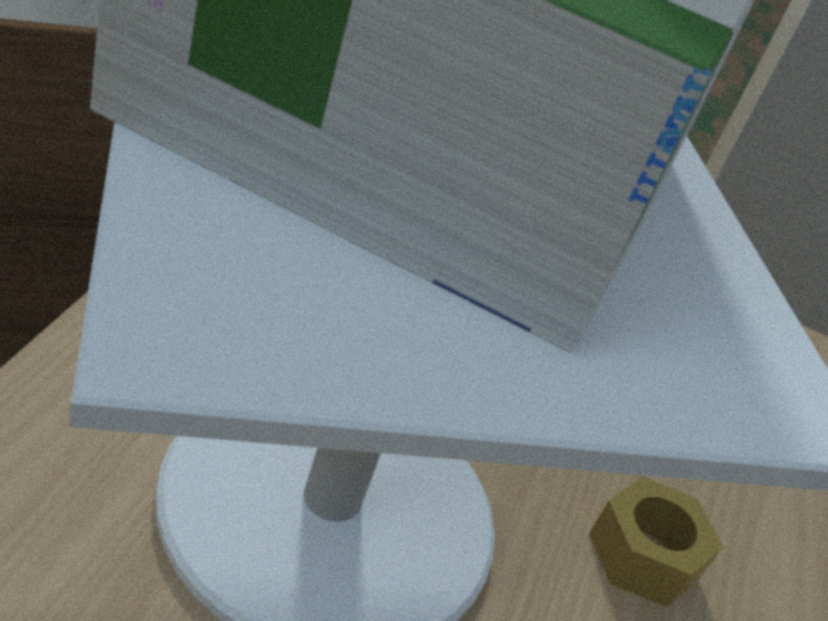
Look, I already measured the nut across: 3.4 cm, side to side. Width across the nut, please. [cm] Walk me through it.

True size ≈ 3.4 cm (your figure)
There's nothing to calculate: the width is 3.4 cm.
